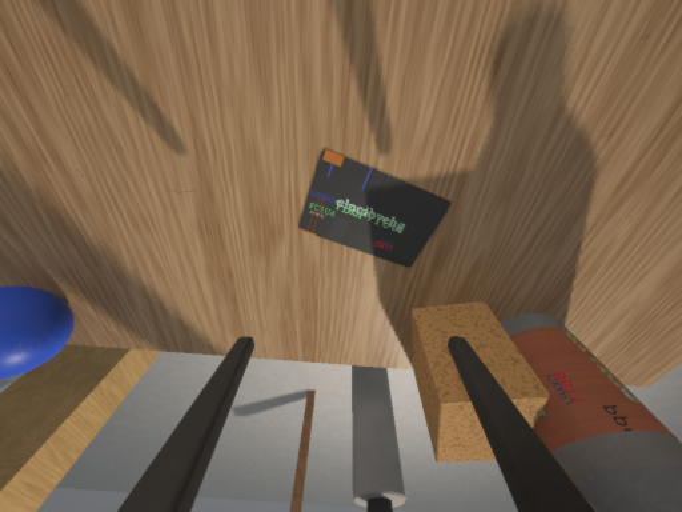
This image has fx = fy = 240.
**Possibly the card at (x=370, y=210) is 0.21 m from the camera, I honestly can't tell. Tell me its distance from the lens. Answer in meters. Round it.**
0.15 m.

